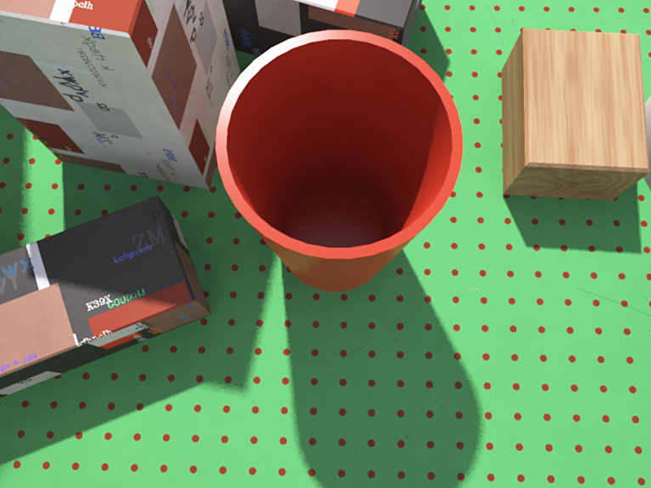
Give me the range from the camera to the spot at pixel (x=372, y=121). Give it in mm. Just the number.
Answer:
226
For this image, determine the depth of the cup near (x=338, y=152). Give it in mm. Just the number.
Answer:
253
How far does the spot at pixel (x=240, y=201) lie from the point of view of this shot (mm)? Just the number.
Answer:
176
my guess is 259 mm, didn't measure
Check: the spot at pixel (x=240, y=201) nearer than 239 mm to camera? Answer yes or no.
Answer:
Yes.
